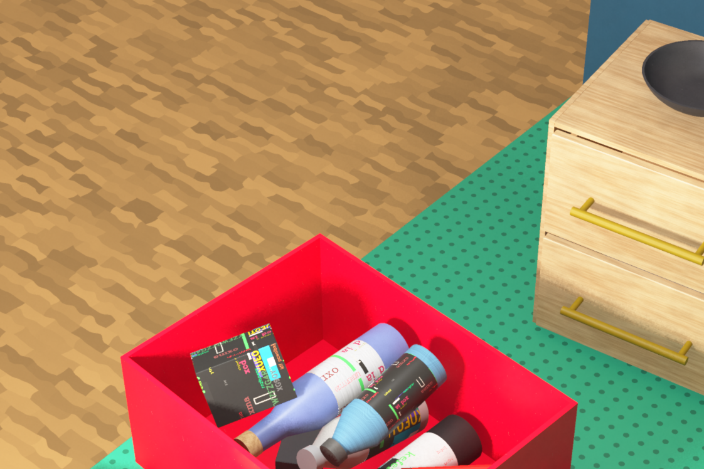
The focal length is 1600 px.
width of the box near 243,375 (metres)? 0.09
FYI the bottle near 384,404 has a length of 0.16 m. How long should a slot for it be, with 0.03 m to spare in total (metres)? 0.19
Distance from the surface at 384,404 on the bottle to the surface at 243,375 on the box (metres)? 0.15
